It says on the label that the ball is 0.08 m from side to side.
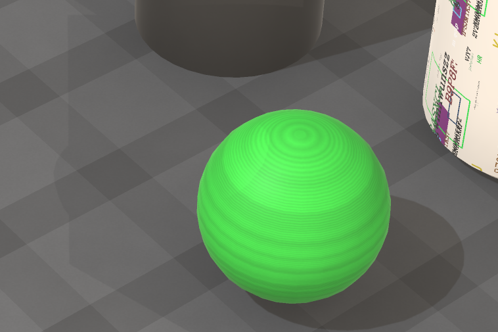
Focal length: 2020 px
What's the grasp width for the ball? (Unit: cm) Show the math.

True span: about 8.0 cm, as given
No estimate is needed, so the answer is 8.0 cm.
